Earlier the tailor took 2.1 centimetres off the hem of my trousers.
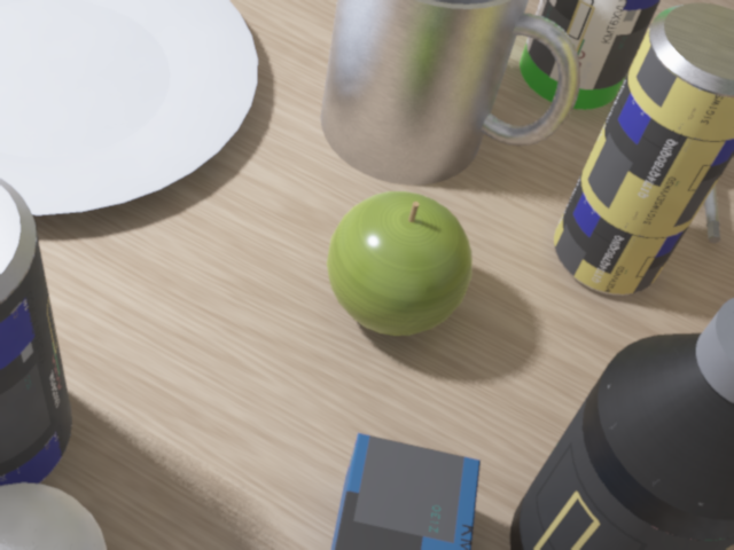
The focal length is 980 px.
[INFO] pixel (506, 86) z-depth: 54.5 centimetres.
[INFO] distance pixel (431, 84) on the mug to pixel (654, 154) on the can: 10.3 centimetres.
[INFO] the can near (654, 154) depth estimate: 39.1 centimetres.
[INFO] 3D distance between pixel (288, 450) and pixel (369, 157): 15.8 centimetres.
